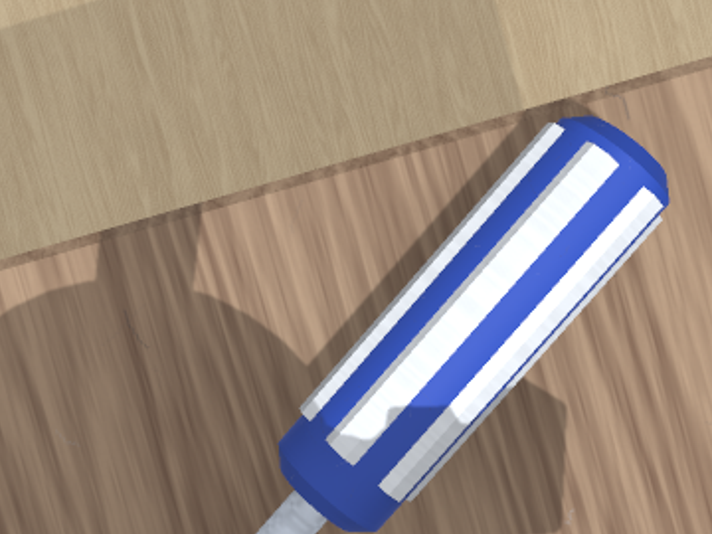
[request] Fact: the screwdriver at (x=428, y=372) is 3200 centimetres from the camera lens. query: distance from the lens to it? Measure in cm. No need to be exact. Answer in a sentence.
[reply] About 18 centimetres, going by the photo. Is 3200 centimetres a typo?
